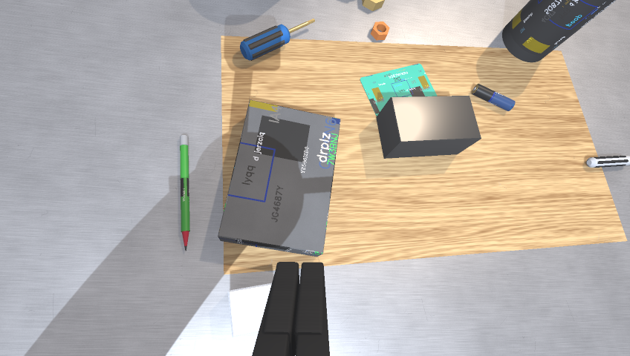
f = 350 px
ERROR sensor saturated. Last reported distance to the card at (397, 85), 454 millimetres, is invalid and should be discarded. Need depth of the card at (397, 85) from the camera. ~416 millimetres
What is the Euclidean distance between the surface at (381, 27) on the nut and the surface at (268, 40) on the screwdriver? ~149 millimetres
